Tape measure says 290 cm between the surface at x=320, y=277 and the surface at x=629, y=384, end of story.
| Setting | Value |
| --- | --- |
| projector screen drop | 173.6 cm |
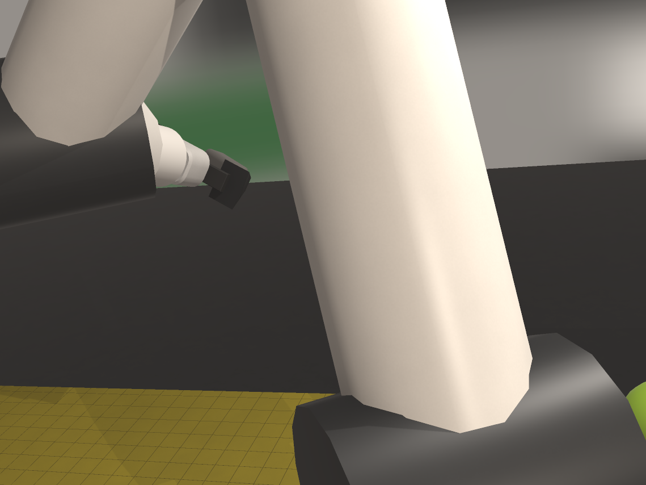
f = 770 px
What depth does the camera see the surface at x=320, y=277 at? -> ~38.5 cm.
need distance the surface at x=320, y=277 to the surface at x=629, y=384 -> 290 cm.
